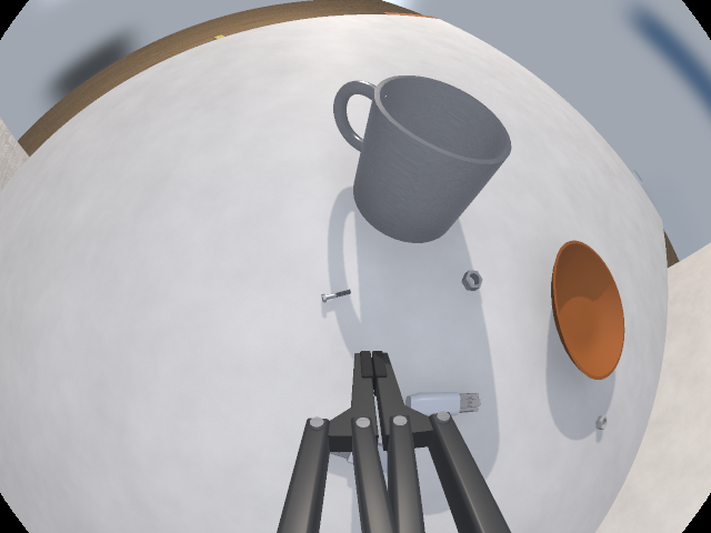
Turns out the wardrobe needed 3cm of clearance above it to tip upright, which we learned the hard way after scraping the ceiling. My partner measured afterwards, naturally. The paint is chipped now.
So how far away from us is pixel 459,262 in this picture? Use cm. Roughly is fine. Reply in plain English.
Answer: Its depth is about 18cm.
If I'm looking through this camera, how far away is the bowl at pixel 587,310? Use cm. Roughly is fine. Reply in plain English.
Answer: Maybe 18cm.
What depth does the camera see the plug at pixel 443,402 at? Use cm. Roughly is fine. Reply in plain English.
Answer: The camera is 13cm from the plug at pixel 443,402.
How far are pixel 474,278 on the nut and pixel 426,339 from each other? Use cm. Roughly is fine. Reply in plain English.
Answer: About 6cm apart.
